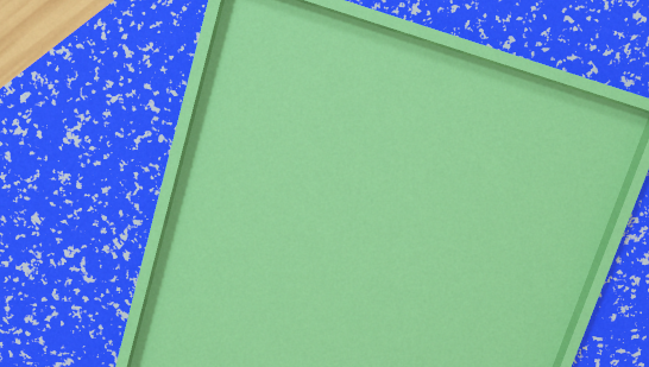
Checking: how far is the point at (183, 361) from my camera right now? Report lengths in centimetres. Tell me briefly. Close to 36.1cm.
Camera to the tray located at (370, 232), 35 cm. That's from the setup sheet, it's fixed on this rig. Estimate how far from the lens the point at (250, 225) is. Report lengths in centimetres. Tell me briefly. That's 35cm.
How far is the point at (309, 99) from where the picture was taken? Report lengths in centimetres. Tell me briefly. The depth is 34.2cm.
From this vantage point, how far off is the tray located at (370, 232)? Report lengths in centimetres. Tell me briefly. Depth: 35cm.
